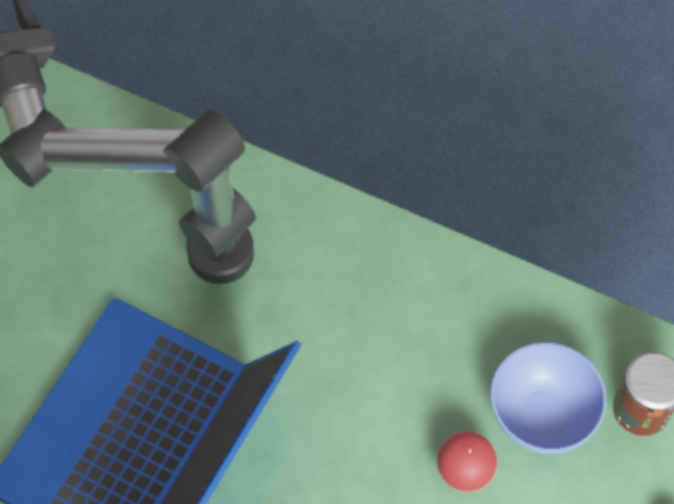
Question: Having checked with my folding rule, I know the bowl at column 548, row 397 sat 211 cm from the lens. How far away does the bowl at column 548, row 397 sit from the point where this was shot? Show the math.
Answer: Depth = 211.0 cm (from the question)
There's nothing to calculate: the depth is 211.0 cm.
